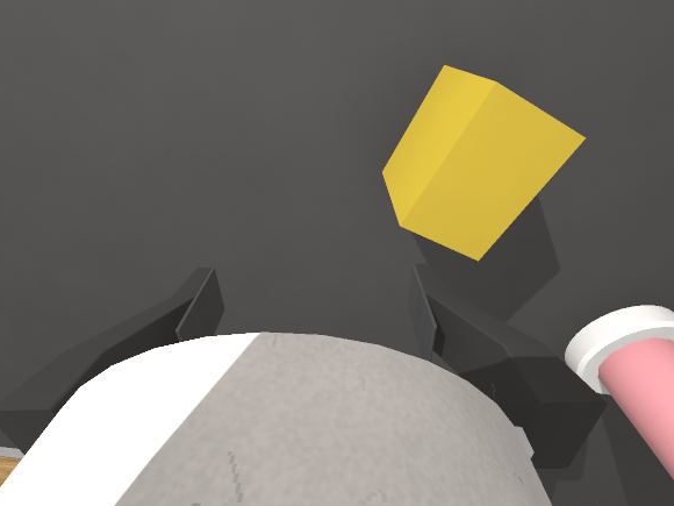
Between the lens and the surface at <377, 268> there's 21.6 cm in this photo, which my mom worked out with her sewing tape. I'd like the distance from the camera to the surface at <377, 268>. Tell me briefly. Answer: The surface at <377, 268> is at a depth of 21.6 cm.
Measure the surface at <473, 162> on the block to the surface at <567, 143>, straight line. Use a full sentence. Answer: The segment joining the surface at <473, 162> on the block and the surface at <567, 143> has a length of 3.2 cm.
